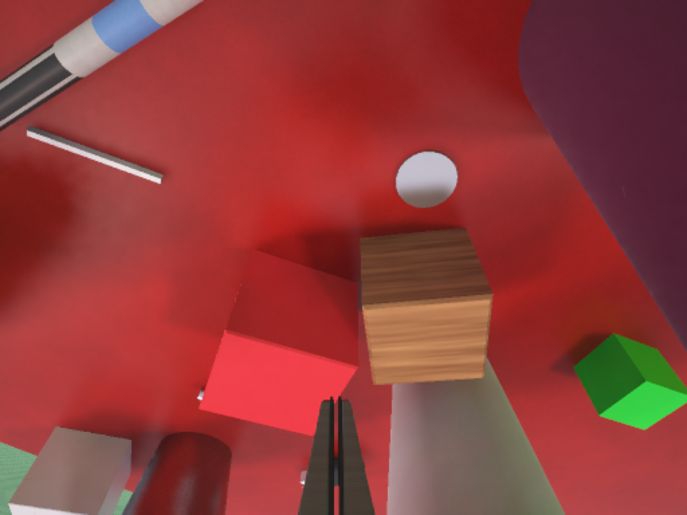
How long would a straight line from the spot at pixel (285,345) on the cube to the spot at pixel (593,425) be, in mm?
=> 206 mm.
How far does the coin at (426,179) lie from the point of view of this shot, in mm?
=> 150 mm.
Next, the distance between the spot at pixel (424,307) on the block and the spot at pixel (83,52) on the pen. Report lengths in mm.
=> 126 mm.
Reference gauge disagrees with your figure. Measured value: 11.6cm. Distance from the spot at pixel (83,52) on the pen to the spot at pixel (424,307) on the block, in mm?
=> 116 mm.
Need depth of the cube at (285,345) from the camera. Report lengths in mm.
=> 128 mm.
